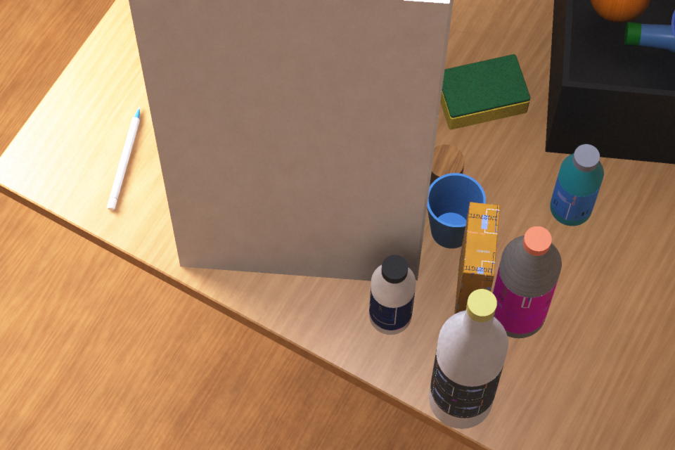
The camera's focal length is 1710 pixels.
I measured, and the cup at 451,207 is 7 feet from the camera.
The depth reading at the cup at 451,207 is 7 feet.
